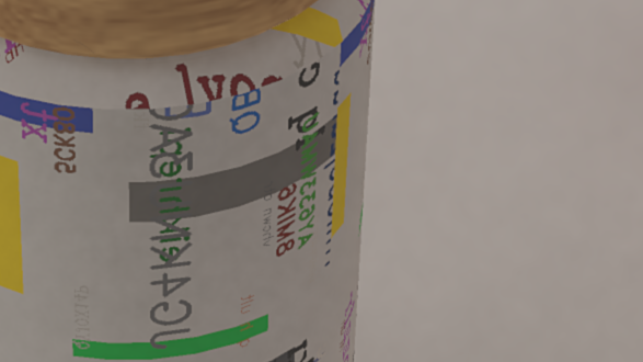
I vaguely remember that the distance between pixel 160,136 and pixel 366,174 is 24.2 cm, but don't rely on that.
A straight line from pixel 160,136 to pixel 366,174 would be 17.8 cm long.
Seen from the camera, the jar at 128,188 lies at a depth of 37.3 cm.
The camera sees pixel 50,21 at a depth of 36.1 cm.
